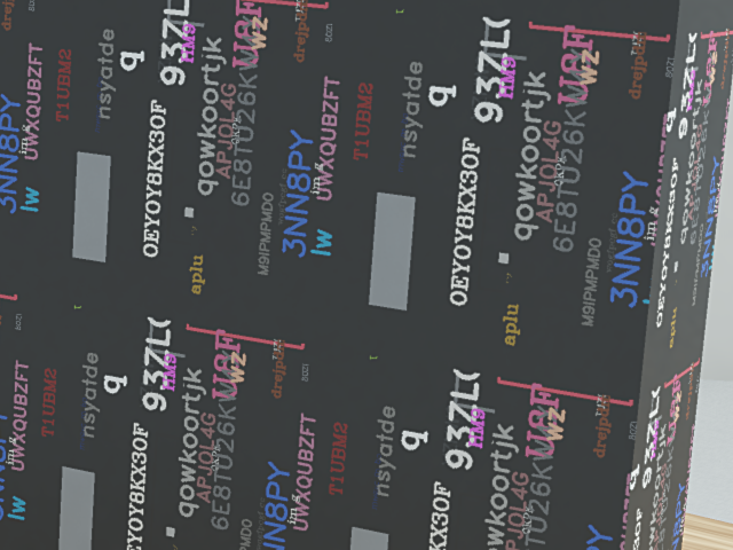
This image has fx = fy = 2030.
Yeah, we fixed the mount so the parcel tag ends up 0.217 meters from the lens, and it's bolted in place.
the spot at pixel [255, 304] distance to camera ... 0.485 meters.
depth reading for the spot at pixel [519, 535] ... 0.466 meters.
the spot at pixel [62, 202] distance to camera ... 0.502 meters.
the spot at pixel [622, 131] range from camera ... 0.443 meters.
